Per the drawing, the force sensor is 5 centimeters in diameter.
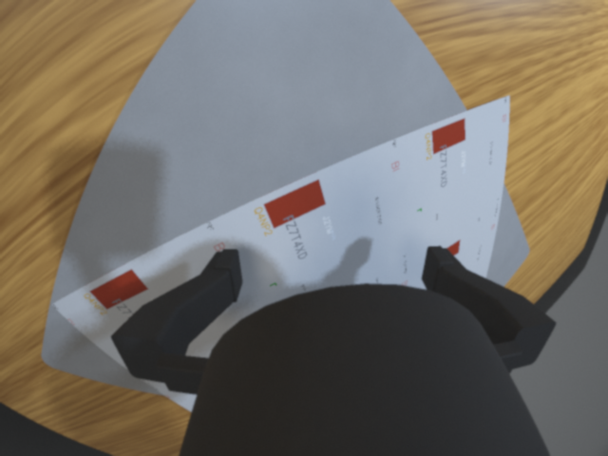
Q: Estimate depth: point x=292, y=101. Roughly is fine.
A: 12 centimeters
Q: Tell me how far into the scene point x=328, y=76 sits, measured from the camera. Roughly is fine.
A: 12 centimeters
